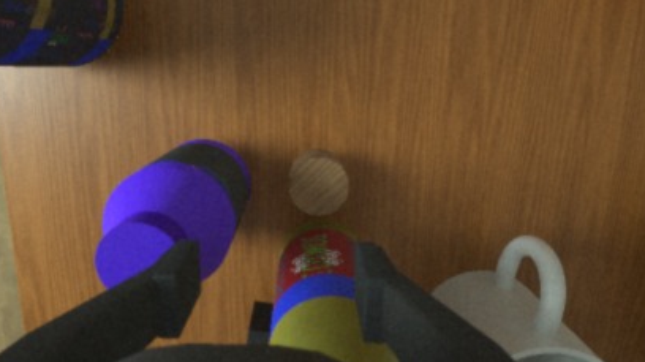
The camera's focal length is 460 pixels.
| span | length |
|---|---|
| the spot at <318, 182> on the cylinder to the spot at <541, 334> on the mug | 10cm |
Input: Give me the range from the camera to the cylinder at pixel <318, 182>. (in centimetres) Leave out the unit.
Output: 19
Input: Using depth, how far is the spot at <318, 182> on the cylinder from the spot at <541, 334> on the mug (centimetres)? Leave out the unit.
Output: 10
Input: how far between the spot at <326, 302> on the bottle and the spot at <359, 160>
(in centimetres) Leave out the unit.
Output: 8.6
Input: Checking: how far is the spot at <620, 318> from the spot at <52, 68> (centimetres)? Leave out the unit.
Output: 29.2
